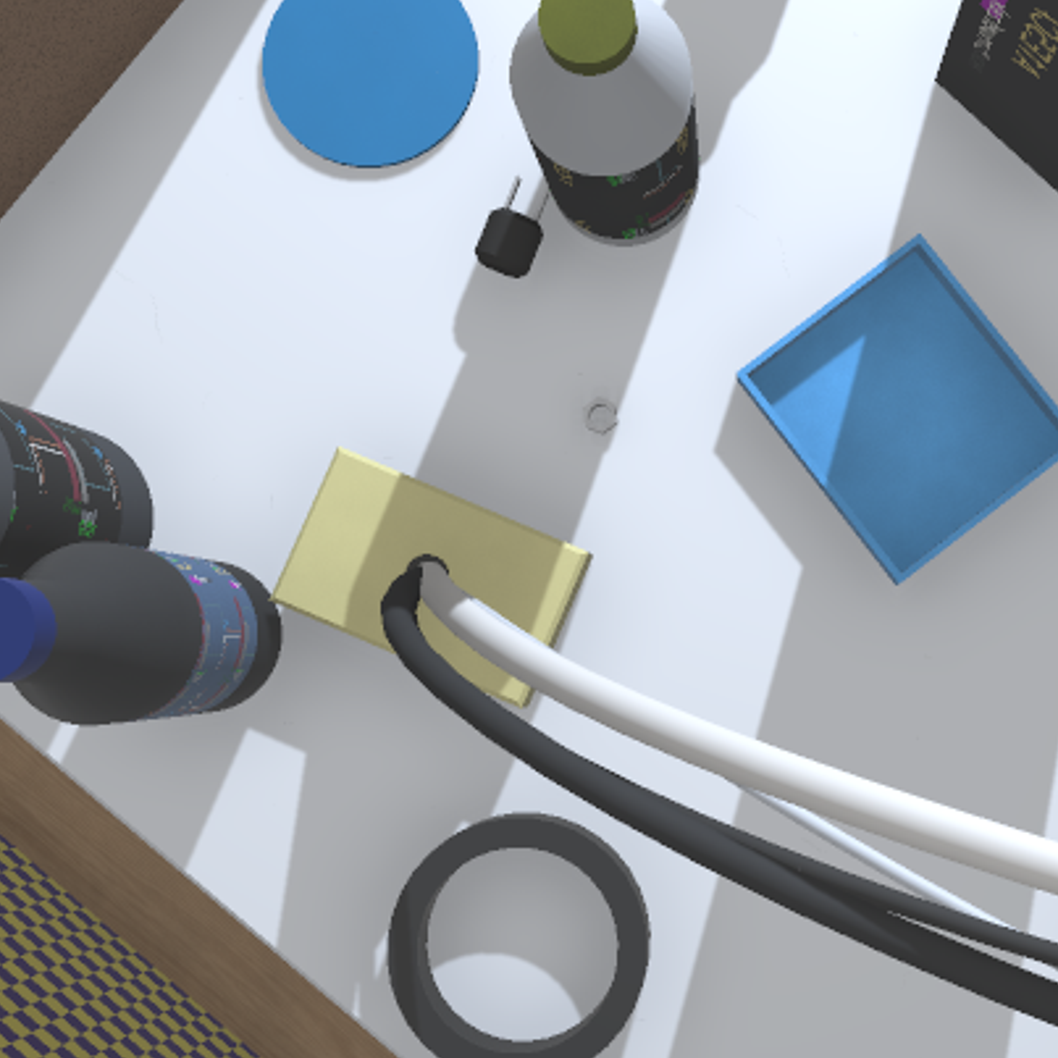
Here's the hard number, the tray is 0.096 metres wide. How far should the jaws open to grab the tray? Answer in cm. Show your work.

Real size ~ 9.6 cm (from the question)
So the width is 9.6 cm.
